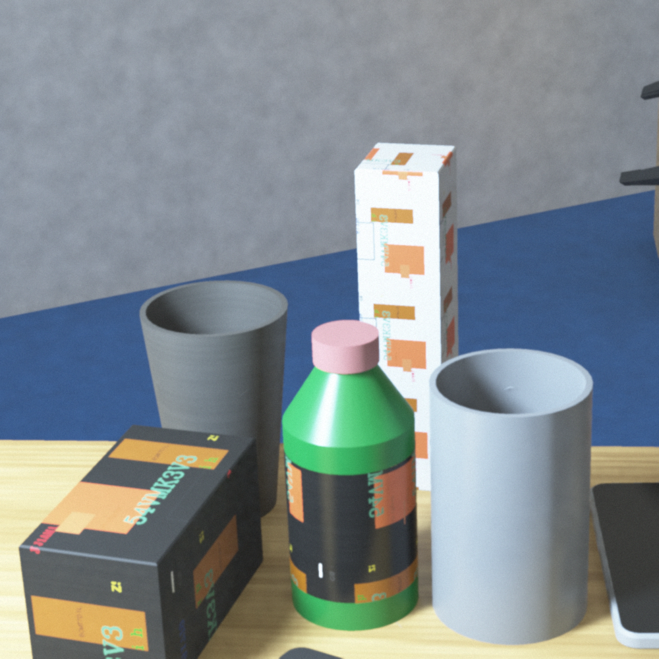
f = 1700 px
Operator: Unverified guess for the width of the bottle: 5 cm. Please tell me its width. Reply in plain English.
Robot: Something like 5.9 cm.
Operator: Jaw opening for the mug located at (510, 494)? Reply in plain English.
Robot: I'd say 7 cm.
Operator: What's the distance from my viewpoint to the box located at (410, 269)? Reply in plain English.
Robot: Close to 85.3 cm.
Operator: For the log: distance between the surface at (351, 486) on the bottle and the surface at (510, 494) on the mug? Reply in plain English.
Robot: The distance is about 7 cm.
